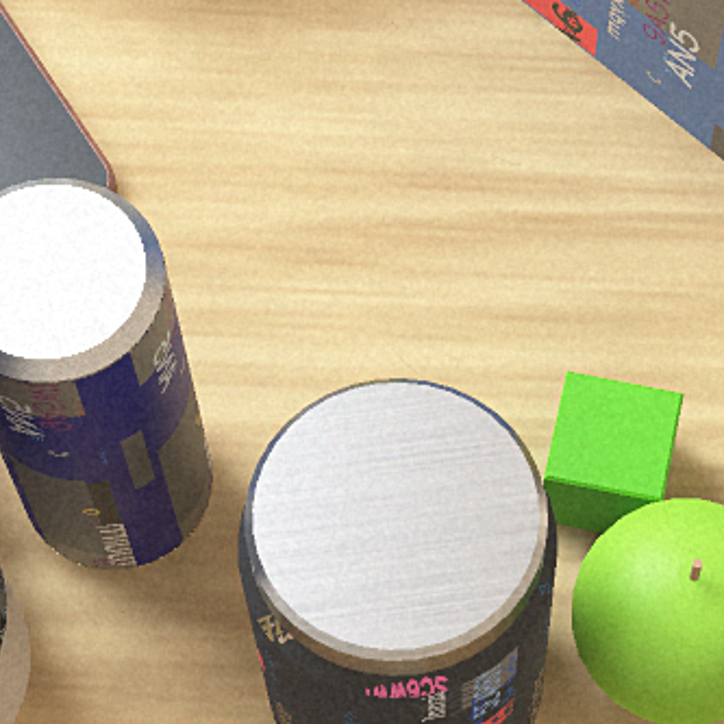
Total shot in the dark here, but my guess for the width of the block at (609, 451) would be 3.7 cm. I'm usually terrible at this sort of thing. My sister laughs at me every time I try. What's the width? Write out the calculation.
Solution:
Depth ≈ 68.0 cm
Opposite edges: (550, 444), (667, 468)
Apparent size = √((667 - 550)² + (468 - 444)²) = 119 px
Focal length ≈ 2520 px
True size = depth · apparent size / focal length = 68.0 · 119 / 2520 = 3.2 cm
